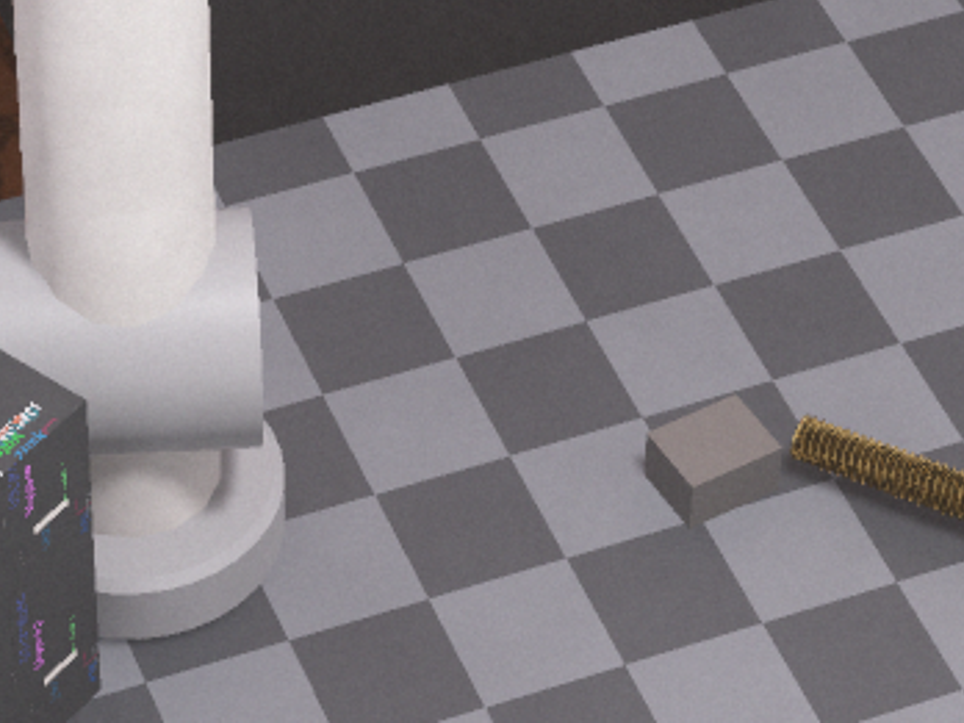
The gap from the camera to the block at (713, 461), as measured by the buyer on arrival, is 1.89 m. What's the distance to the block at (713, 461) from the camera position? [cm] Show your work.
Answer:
Depth = 189.0 cm (as stated)
No estimate is needed, so the answer is 189.0 cm.
